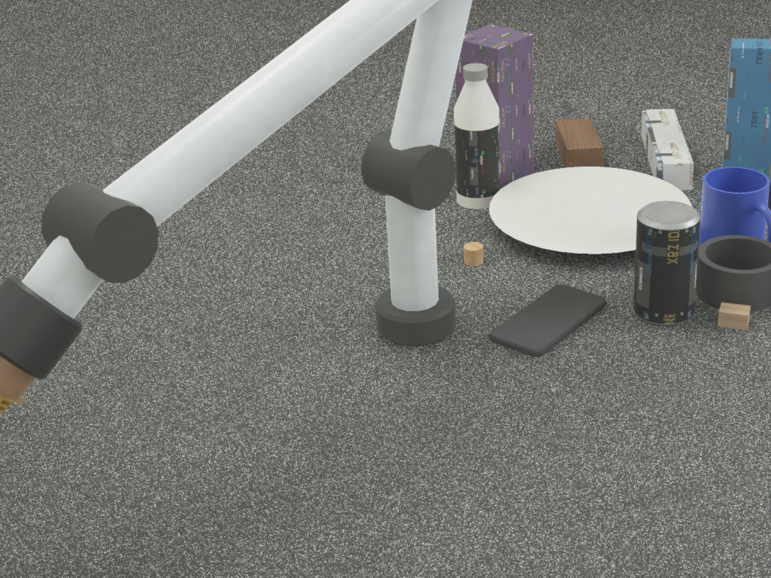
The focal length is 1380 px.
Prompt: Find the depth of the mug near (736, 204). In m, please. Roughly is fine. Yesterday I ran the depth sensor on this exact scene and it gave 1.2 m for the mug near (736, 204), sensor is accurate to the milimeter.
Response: 1.2

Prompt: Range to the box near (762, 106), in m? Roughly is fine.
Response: 1.3

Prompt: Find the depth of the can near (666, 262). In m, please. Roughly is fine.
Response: 1.1

